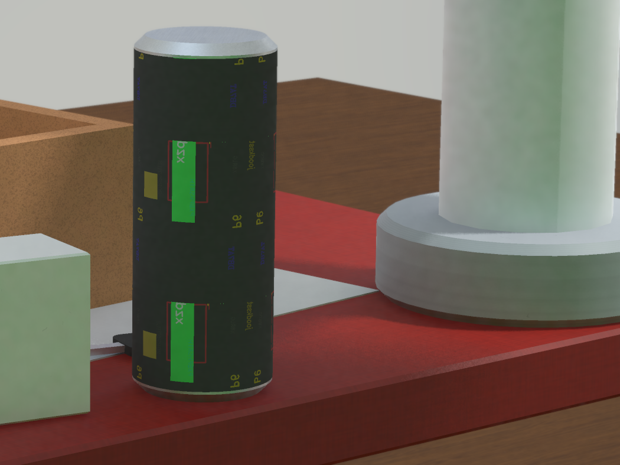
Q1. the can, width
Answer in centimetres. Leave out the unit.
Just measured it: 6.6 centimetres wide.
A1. 6.6

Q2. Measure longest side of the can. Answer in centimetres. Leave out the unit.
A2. 17.5

